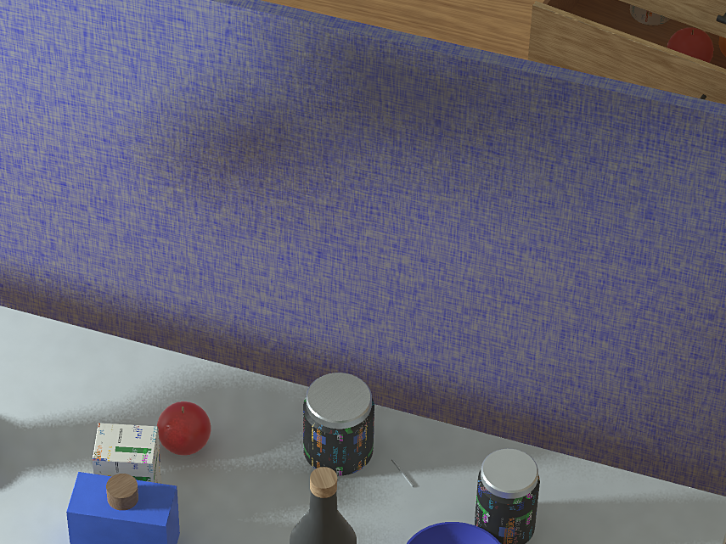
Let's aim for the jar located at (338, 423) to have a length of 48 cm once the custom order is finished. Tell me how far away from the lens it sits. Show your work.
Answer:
Physical size ~ 12.9 cm
Edges: (338, 372), (338, 475)
Size in pixels = 475 - 372 = 103 px
Focal length ~ 2630 px
Depth = focal length * physical size / size in pixels = 2630 * 12.9 / 103 = 329.4 cm
